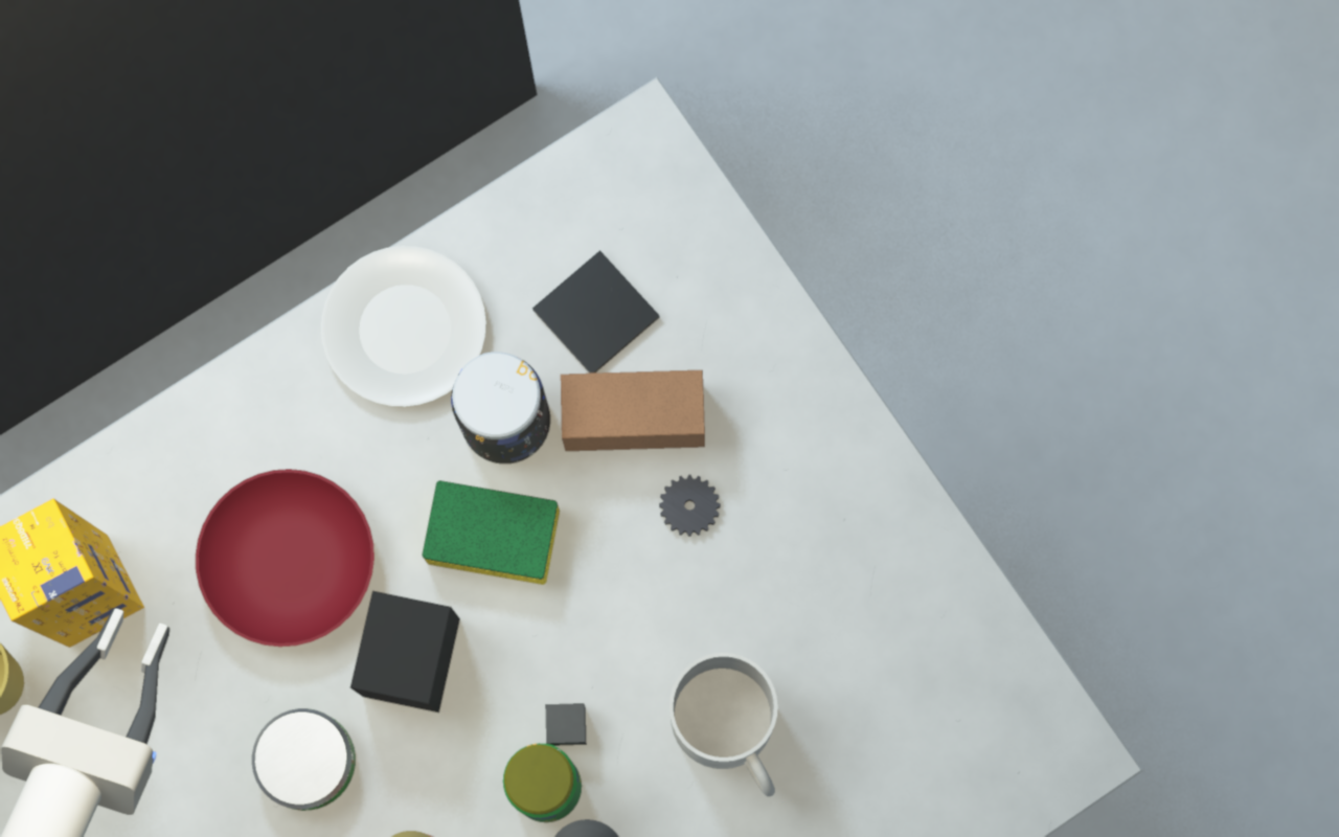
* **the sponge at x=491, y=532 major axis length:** 0.11 meters
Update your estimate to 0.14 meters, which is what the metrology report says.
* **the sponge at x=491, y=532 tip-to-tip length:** 0.14 meters
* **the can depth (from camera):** 2.68 meters
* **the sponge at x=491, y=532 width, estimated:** 0.09 meters
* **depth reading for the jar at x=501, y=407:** 2.65 meters
